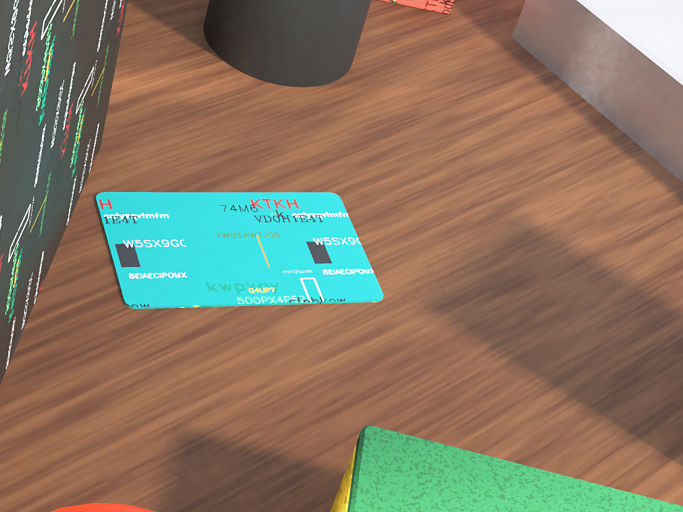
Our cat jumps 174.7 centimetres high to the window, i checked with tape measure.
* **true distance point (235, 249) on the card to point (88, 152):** 5.6 centimetres.
